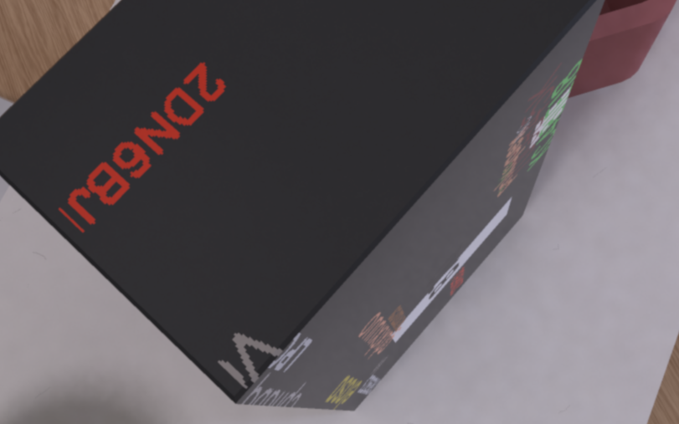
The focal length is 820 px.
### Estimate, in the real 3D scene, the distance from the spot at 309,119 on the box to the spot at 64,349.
21.2 cm

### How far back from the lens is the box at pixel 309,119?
14 cm

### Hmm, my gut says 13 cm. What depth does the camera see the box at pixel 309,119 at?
14 cm

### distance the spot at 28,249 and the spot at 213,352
21.9 cm

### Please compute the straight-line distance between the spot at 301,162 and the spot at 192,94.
2.3 cm

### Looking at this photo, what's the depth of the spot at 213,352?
13.2 cm

